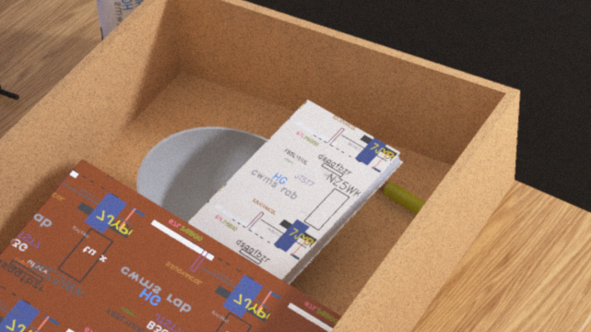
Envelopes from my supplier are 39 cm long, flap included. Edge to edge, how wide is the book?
17 cm
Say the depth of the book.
164 cm
